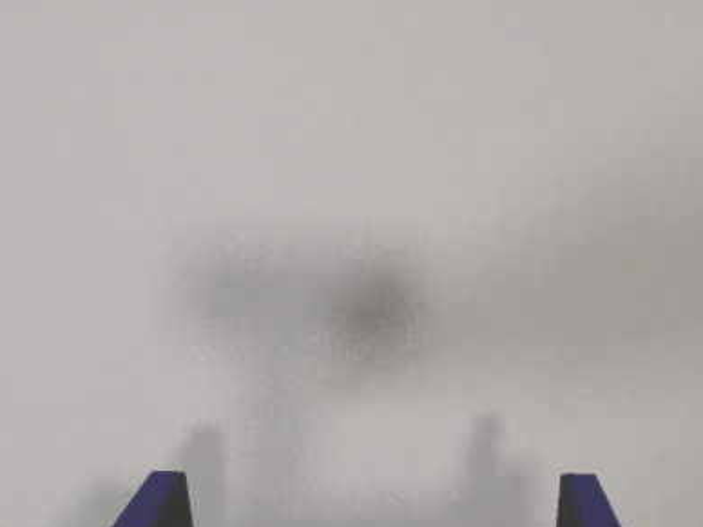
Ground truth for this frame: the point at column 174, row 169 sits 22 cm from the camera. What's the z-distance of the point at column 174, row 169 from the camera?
22 cm
